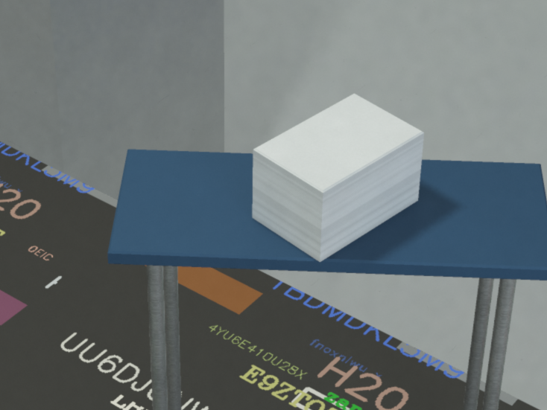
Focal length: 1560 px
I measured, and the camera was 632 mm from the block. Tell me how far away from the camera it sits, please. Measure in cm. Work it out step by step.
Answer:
Depth ~ 63.2 cm (your figure)
Answer: 63.2 cm
